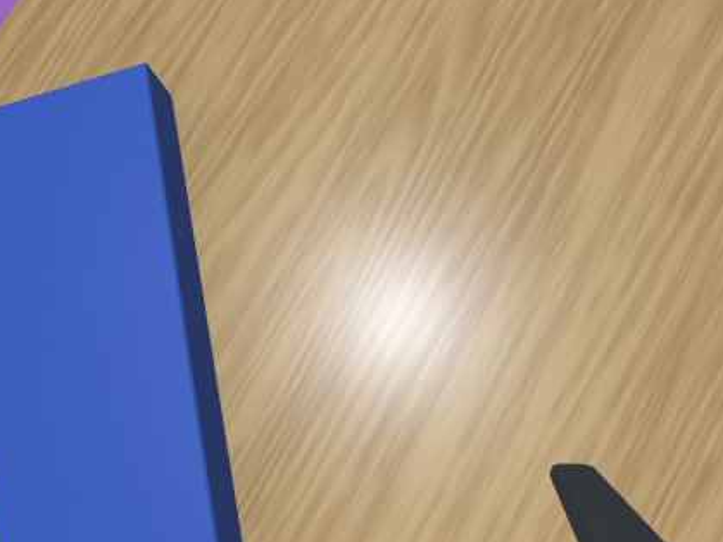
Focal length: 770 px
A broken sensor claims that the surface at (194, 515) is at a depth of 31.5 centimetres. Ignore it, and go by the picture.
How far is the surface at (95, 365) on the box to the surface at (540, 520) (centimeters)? 15
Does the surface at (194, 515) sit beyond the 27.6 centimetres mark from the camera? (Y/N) N
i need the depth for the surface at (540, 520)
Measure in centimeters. 24.5
